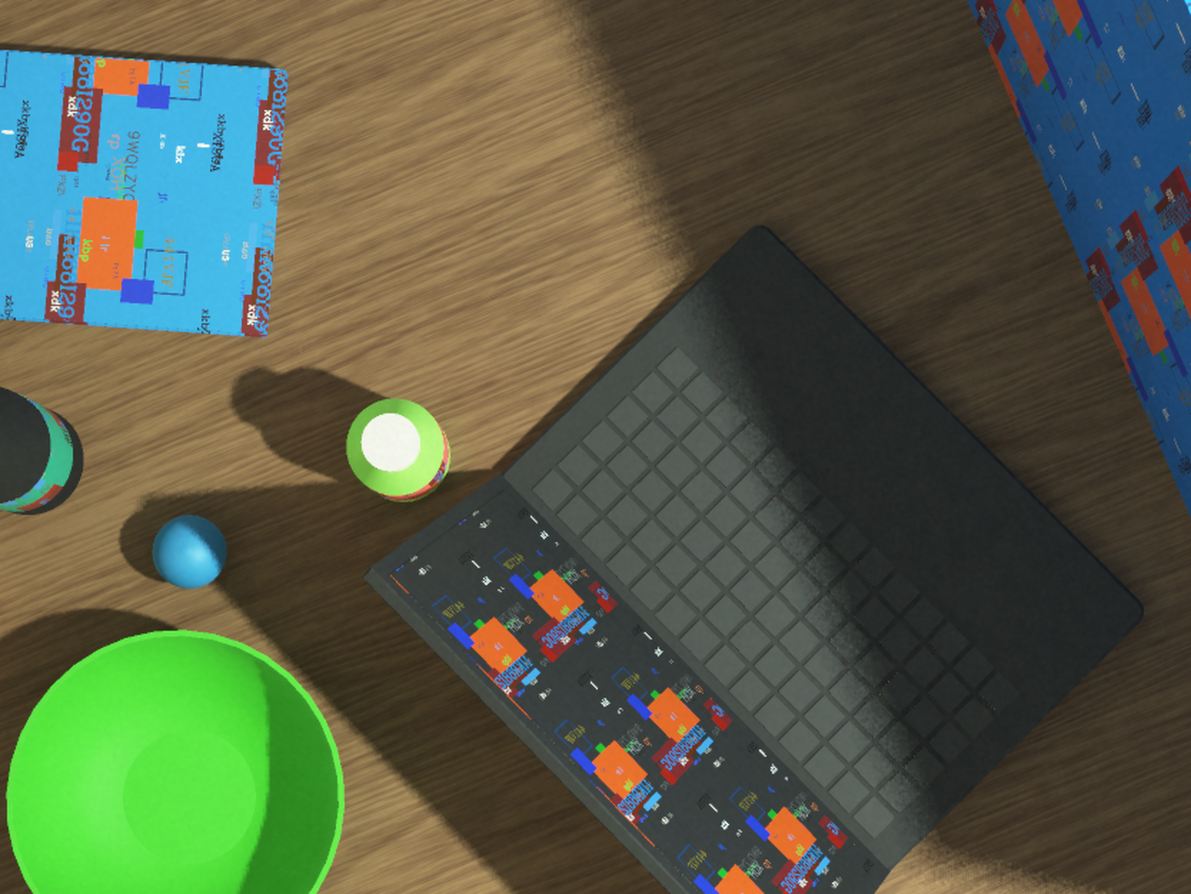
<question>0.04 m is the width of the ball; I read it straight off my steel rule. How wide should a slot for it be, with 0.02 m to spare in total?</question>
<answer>0.06 m</answer>
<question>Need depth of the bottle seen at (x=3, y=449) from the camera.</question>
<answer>1.97 m</answer>
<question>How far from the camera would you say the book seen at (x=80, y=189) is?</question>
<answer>2.14 m</answer>
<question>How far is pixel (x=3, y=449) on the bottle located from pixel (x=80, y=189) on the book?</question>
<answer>0.22 m</answer>
